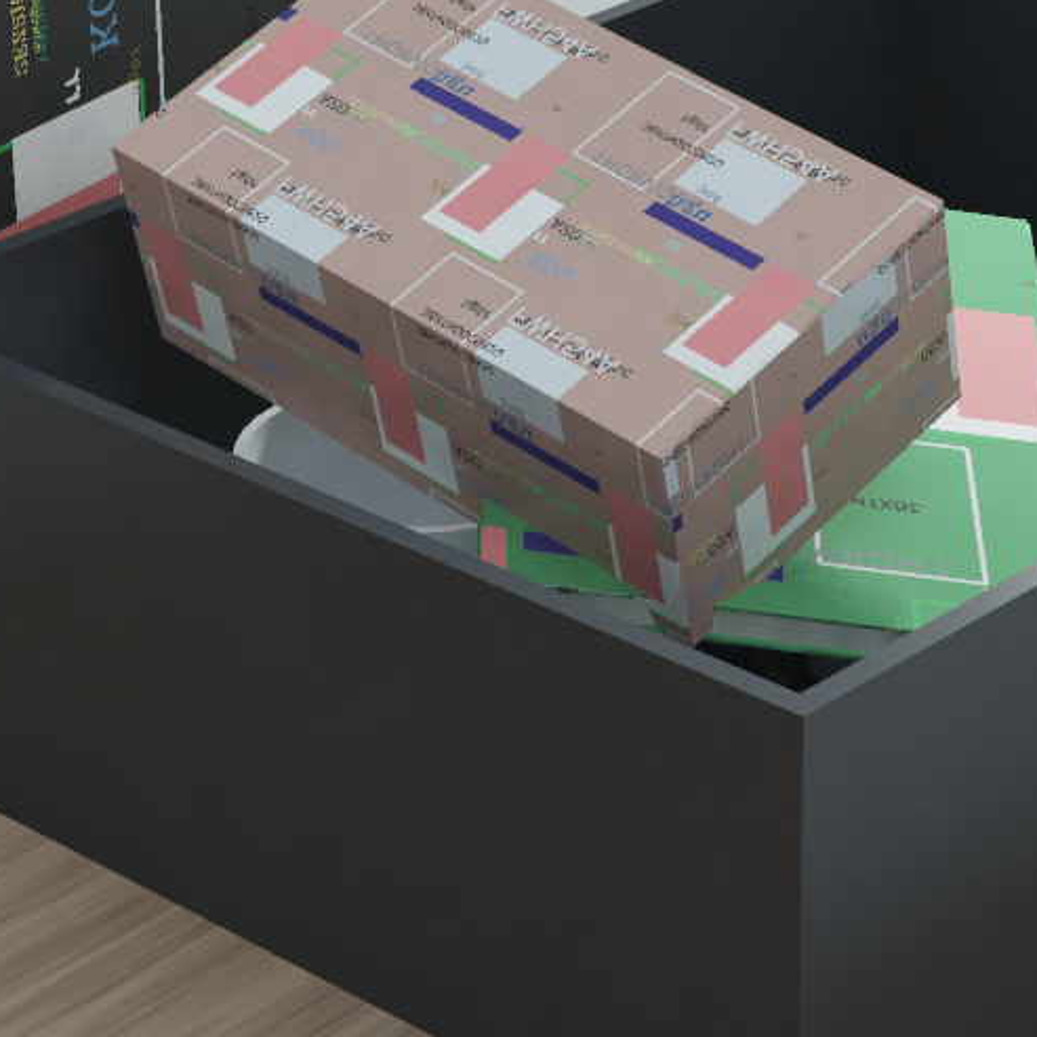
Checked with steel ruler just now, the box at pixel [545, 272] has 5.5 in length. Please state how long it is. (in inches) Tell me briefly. It's 5.5 in.
